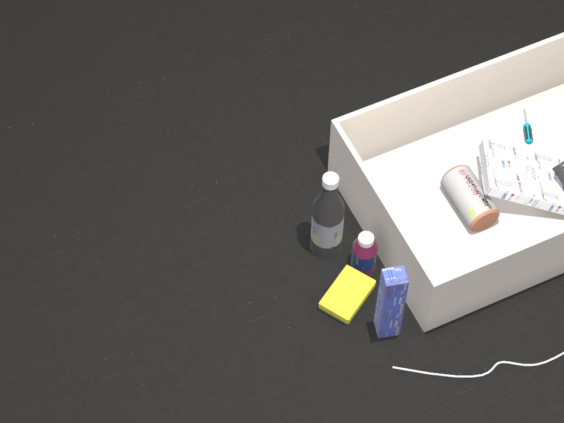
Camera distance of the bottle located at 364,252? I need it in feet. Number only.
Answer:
7.8
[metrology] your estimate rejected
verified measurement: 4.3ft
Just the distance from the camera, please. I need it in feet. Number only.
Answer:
4.3
